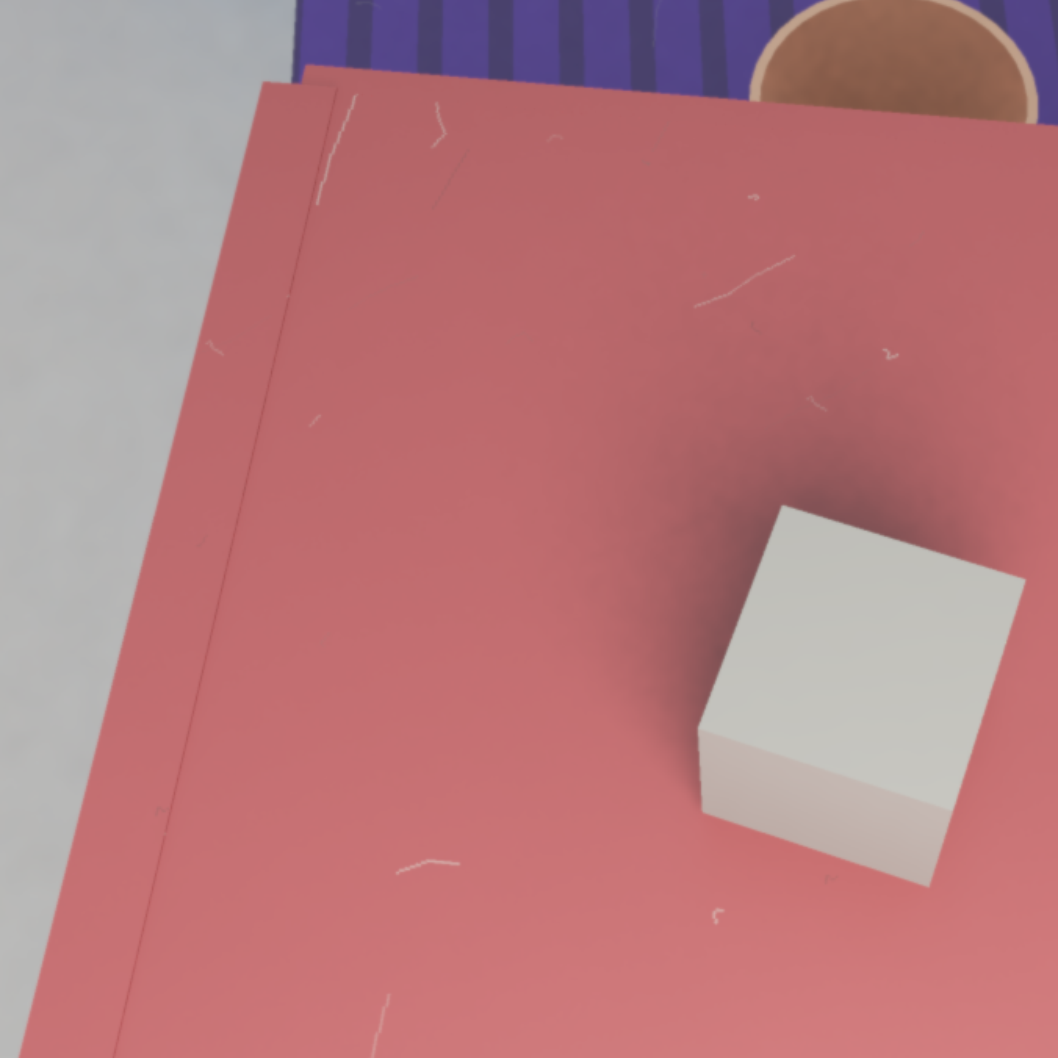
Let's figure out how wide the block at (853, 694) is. In reality, the block at (853, 694) is 1 in wide.
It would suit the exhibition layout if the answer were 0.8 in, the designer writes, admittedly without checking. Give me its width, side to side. The block at (853, 694) measures 1 in across.
